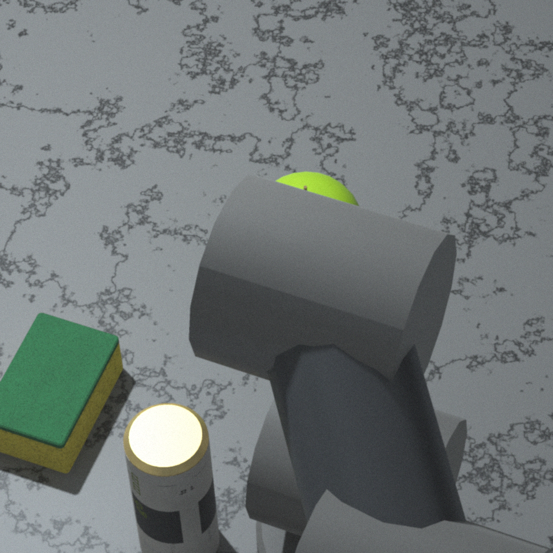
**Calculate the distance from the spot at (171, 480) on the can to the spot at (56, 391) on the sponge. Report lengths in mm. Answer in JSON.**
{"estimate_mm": 174}

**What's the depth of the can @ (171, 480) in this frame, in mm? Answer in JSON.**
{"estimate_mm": 1303}

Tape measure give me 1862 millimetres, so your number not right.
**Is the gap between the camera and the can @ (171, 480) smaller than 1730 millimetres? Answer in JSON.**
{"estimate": false}

